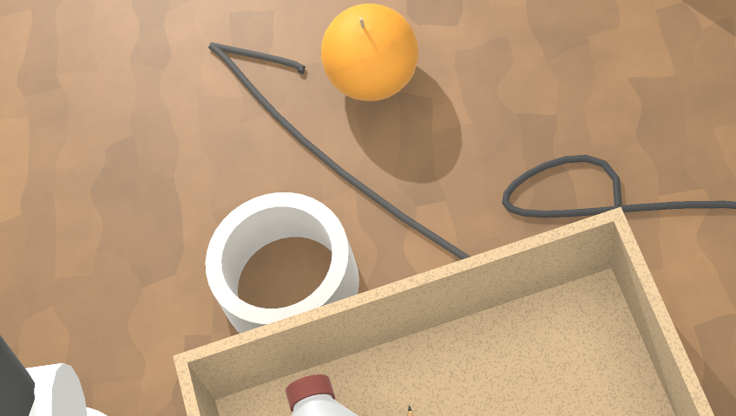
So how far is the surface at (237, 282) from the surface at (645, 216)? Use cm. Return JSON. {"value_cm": 28.9}
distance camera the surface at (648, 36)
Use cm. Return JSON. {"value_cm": 98.5}
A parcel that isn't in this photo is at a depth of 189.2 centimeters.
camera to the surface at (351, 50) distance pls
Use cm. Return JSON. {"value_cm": 94.3}
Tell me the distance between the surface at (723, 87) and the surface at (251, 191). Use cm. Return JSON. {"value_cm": 35.1}
